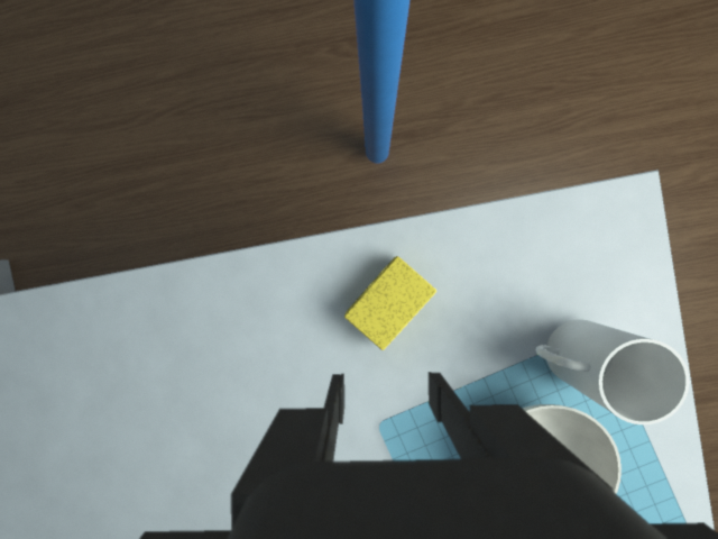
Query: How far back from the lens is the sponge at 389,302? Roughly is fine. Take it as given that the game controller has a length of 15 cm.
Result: 42 cm
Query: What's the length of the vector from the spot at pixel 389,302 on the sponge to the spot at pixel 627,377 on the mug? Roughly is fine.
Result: 31 cm
